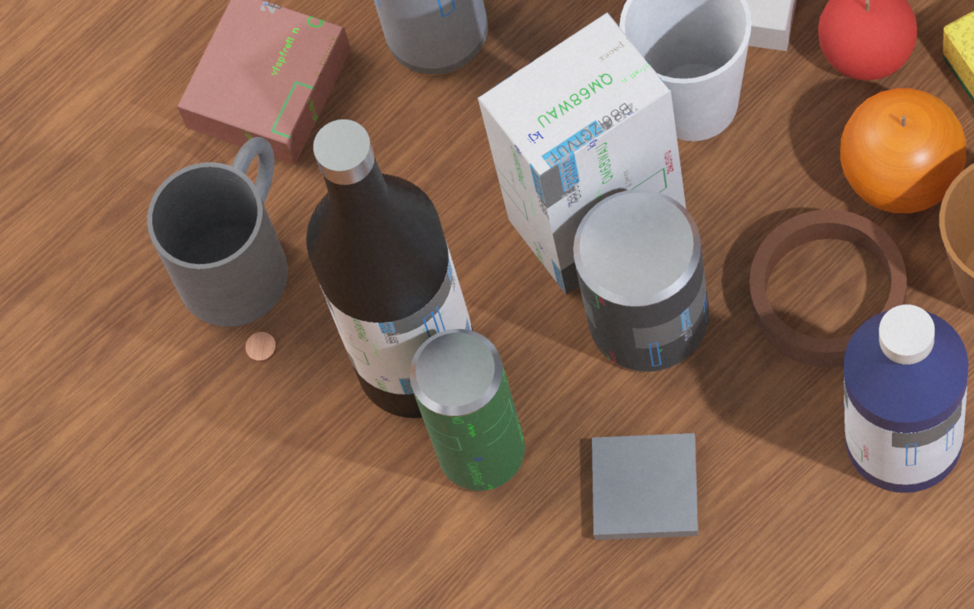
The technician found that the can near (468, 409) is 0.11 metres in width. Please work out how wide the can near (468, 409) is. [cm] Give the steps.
True size = 11.0 cm (your figure)
No estimate is needed, so the answer is 11.0 cm.
